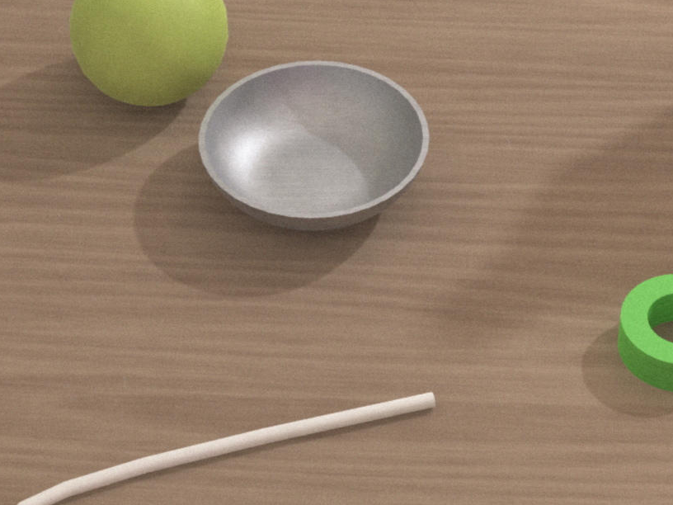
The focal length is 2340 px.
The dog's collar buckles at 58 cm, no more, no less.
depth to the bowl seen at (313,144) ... 117 cm
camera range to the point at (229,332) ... 108.8 cm
